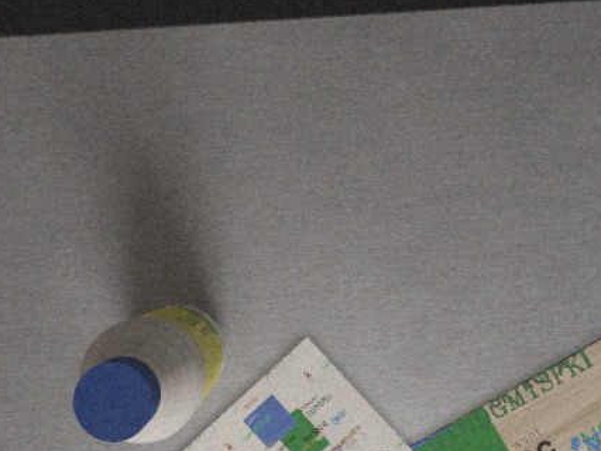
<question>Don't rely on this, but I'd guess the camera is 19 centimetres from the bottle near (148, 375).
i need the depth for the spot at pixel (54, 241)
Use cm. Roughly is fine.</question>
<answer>It's about 32 centimetres away.</answer>
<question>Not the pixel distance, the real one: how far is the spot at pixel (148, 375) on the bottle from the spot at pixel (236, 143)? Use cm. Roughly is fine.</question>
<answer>16 centimetres or so.</answer>
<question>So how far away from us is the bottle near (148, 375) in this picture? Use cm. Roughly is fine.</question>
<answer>21 centimetres, roughly.</answer>
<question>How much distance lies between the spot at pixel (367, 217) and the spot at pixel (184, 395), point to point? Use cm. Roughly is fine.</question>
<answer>roughly 15 centimetres</answer>
